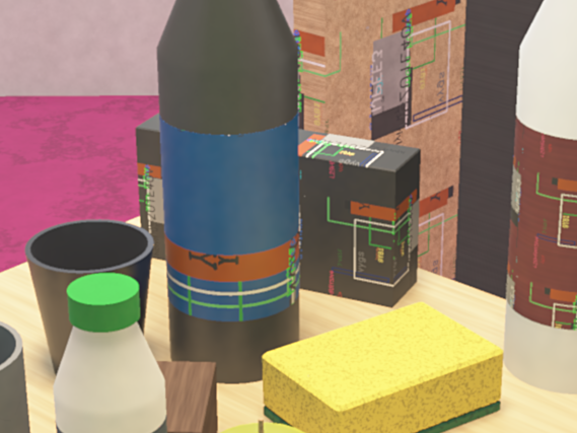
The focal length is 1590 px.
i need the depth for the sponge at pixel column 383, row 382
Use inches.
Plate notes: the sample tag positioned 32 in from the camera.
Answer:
32.2 in
